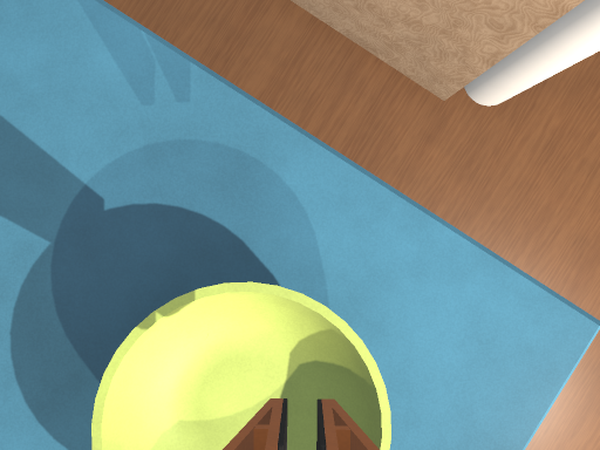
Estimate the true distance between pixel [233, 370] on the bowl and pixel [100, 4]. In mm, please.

About 138 mm

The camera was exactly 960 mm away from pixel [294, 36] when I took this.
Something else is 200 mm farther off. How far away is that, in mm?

1160 mm

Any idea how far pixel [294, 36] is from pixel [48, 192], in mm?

About 823 mm

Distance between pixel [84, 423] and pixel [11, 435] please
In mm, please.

About 26 mm

